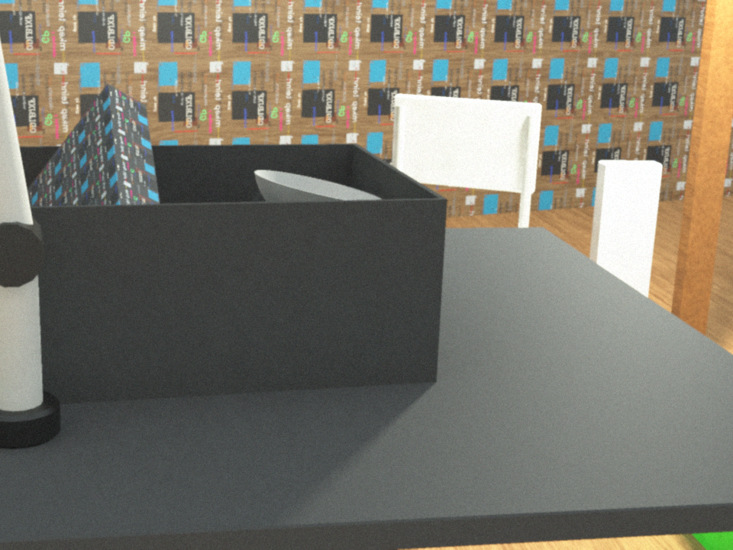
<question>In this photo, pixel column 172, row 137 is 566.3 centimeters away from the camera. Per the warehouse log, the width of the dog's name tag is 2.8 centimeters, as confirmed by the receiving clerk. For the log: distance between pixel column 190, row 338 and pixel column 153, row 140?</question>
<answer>about 433.9 centimeters</answer>
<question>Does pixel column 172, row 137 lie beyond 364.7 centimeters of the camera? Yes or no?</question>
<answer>yes</answer>
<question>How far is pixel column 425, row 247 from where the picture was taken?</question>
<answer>about 148.4 centimeters</answer>
